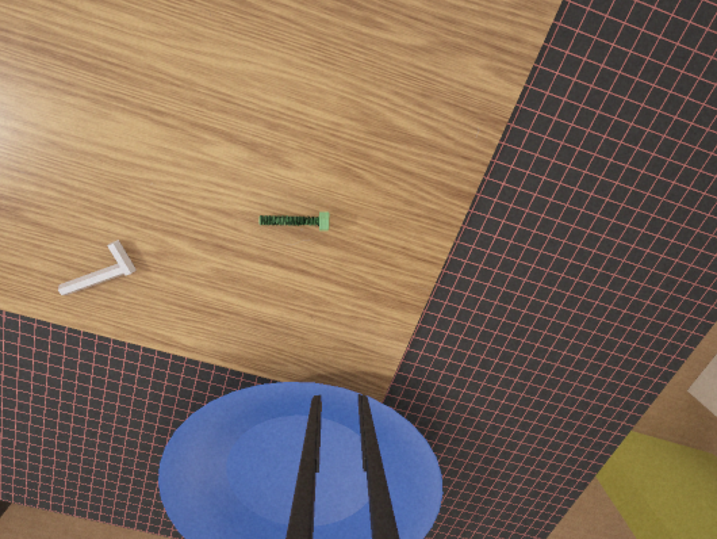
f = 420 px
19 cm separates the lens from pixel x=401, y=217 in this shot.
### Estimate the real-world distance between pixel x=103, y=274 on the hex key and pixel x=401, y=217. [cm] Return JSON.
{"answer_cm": 14.1}

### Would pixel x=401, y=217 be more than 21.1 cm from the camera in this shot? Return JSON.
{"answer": false}

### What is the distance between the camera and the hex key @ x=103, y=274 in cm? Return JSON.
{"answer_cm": 18.9}

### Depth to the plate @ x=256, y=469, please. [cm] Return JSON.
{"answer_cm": 24.5}

